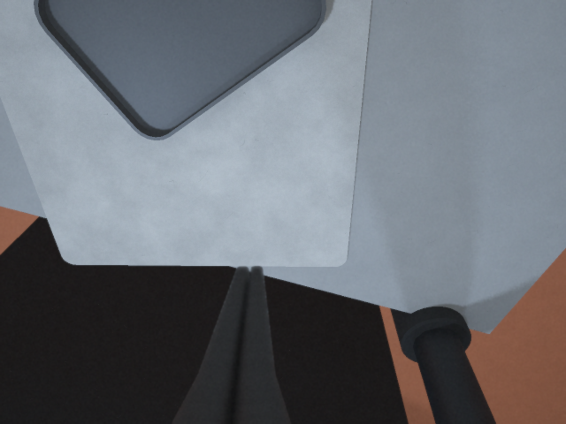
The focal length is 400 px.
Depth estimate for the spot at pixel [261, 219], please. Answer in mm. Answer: 447 mm
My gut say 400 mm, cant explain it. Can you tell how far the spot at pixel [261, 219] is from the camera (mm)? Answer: 447 mm
